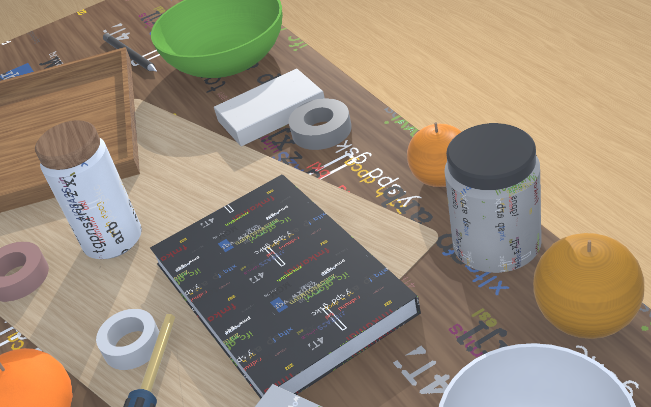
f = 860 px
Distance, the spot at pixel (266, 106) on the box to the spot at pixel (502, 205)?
13.8 in.
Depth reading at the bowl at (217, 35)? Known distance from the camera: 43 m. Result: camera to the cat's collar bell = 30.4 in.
43 m can't be right. It looks like about 43 in.
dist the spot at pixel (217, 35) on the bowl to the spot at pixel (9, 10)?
87.1 in.
